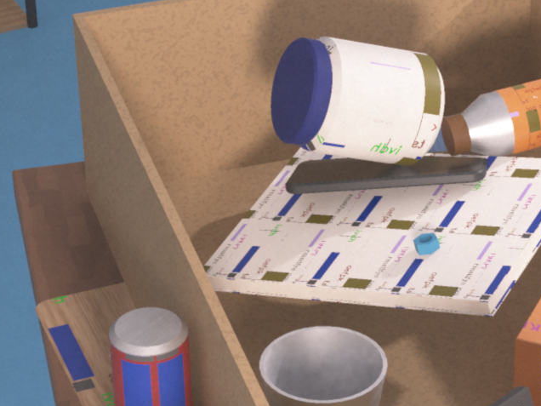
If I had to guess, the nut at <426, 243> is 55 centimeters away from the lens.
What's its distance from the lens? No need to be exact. 160 centimeters
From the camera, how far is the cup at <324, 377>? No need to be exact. 159 centimeters
